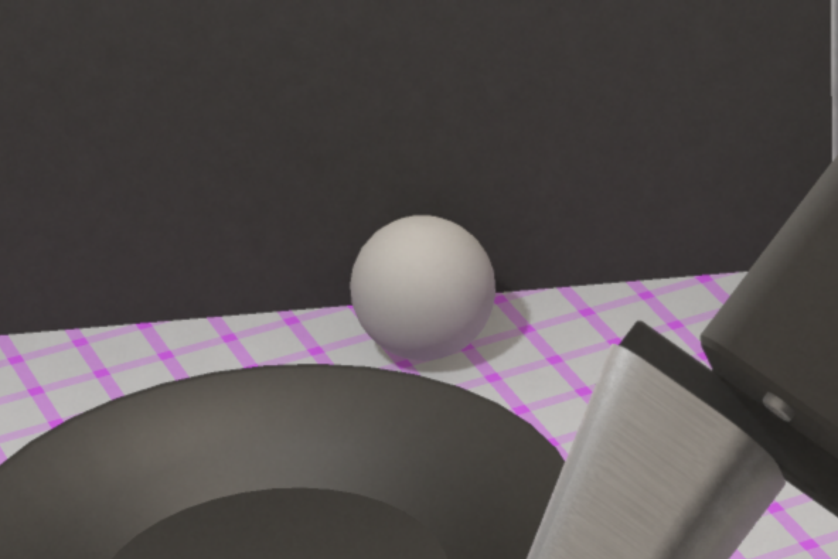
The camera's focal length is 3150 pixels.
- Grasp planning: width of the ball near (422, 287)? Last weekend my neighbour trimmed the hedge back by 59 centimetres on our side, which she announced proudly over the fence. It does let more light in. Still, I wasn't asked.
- 4.2 centimetres
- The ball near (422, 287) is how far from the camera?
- 91.4 centimetres
